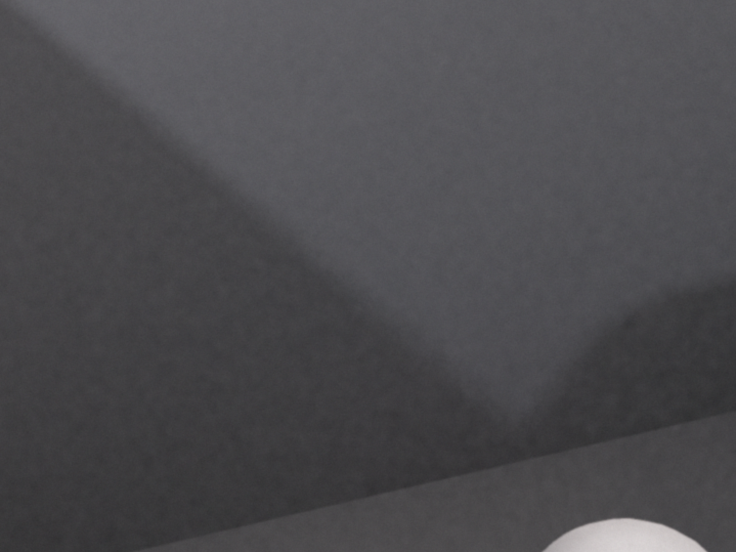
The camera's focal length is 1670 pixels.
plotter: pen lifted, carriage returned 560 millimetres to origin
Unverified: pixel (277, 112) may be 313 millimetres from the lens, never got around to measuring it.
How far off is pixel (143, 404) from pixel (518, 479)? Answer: 139 millimetres
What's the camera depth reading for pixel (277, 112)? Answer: 434 millimetres
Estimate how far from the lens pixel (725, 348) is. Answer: 560 millimetres
